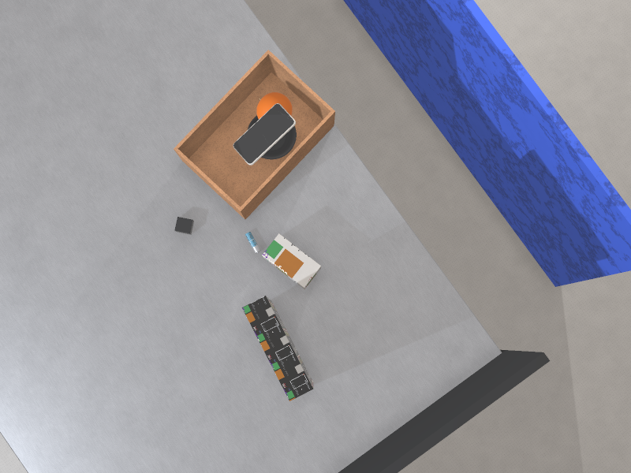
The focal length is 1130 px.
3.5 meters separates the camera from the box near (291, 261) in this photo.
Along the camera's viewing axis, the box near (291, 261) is 3.5 meters out.
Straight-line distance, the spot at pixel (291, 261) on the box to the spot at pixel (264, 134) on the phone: 0.4 meters.
